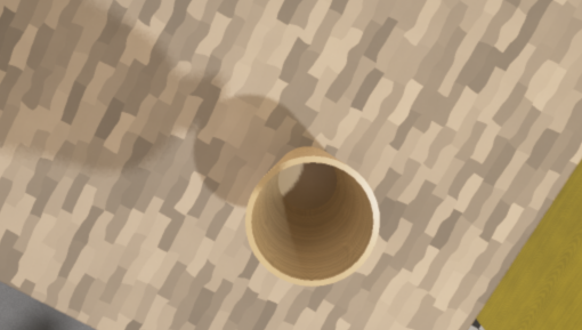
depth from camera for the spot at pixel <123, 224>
39.2 centimetres
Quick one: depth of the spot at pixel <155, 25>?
37 centimetres
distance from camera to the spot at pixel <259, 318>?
40.2 centimetres
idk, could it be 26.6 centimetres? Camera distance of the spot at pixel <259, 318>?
40.2 centimetres
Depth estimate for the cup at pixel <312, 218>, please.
36.6 centimetres
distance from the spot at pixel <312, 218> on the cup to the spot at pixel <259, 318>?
9.2 centimetres
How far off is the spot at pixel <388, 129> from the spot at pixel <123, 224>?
19.7 centimetres
